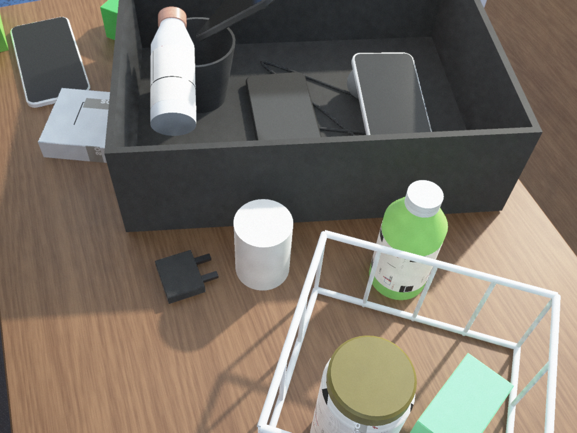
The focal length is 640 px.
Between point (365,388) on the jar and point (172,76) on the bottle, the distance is 365 millimeters.
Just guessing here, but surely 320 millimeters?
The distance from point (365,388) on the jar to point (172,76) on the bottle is 365 millimeters.
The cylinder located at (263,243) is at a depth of 563 millimeters.
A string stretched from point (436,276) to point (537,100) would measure 648 millimeters.
